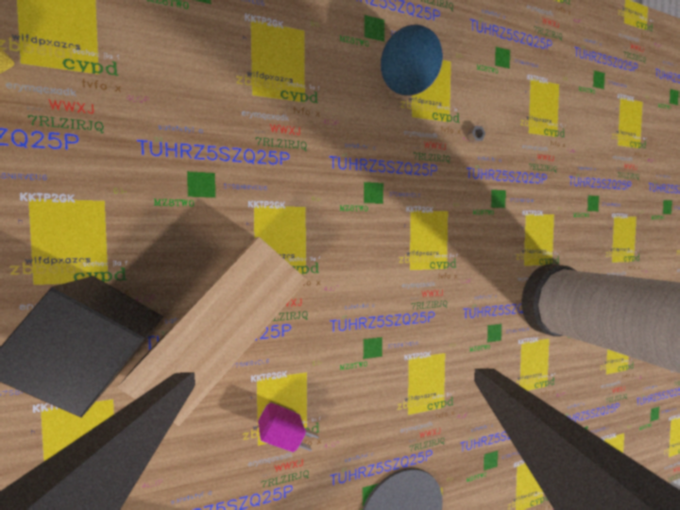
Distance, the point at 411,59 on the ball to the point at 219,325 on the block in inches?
About 10.7 in
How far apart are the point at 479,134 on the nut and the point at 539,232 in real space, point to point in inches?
About 5.9 in
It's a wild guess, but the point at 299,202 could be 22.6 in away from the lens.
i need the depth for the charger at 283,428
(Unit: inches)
About 10.6 in
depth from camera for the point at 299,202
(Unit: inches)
About 11.6 in
